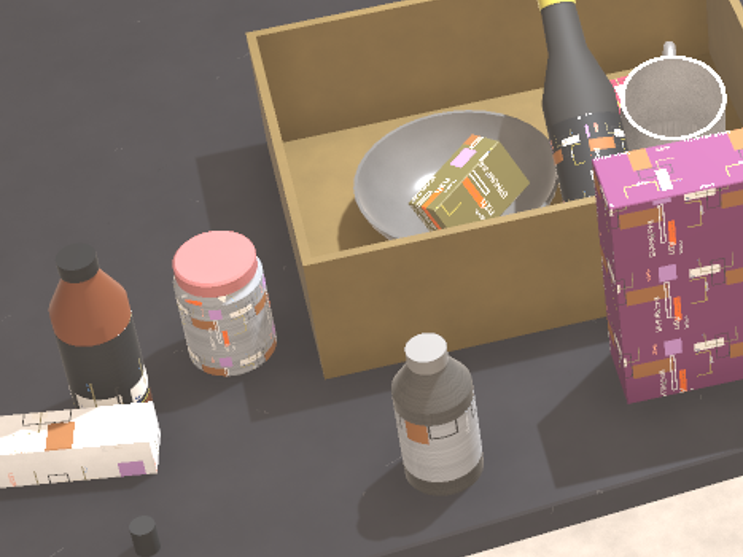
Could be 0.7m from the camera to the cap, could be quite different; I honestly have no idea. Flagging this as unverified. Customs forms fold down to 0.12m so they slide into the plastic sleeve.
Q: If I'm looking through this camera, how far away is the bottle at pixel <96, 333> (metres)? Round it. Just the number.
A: 2.1
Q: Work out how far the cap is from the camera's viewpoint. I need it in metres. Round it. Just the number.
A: 2
